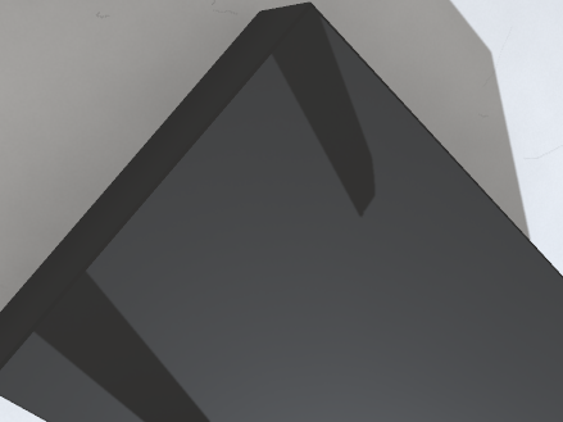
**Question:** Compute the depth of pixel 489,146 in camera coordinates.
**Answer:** 0.224 m

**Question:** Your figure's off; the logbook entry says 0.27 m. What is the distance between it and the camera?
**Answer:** 0.27 m

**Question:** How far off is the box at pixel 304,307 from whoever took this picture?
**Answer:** 0.202 m

